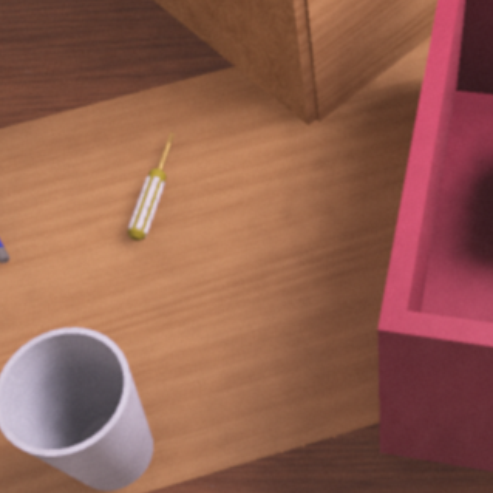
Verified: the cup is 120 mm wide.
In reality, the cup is 120 mm wide.
